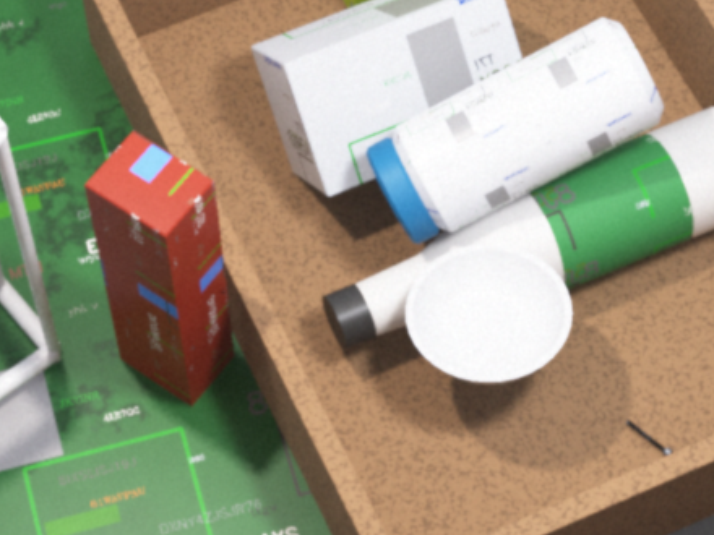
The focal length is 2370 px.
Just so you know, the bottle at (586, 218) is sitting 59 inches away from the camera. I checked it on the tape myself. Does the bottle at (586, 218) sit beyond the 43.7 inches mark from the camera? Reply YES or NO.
YES.

